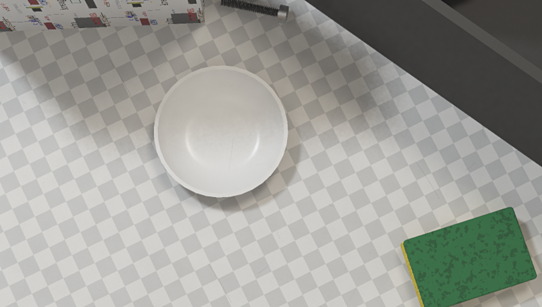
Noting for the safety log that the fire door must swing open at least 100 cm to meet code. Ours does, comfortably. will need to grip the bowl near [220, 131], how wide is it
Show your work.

Depth ≈ 88.1 cm
Opposite edges: (161, 101), (279, 160)
Size in the image = √((279 - 161)² + (160 - 101)²) = 132 px
Focal length ≈ 1110 px
Real size = depth × size in the image / focal length = 88.1 × 132 / 1110 = 10.5 cm
